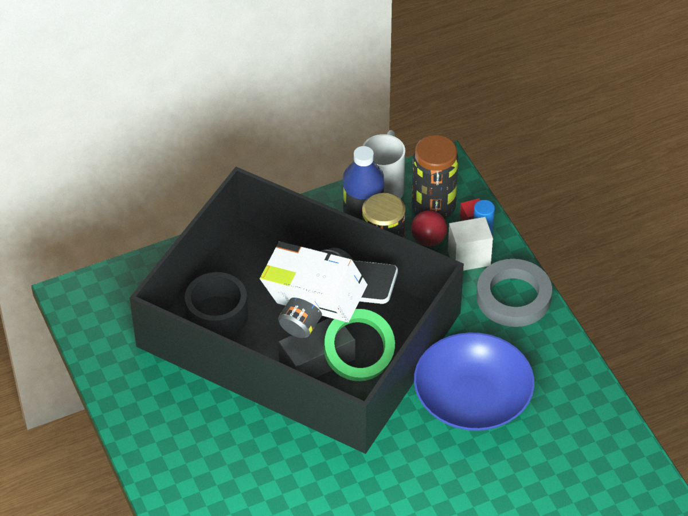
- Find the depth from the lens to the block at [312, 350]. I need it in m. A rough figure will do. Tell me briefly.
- 3 m from the camera.
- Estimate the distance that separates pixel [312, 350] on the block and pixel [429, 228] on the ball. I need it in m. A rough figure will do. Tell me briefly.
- roughly 0.3 m
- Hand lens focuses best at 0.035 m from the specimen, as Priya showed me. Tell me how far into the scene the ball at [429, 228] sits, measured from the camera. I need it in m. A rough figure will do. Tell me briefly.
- That's 3.2 m.
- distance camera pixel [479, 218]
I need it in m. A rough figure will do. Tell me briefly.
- Maybe 3.2 m.
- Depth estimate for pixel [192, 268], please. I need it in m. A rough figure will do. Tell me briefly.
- Around 3.1 m.
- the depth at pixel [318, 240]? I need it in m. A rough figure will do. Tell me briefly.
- Depth: 3.2 m.
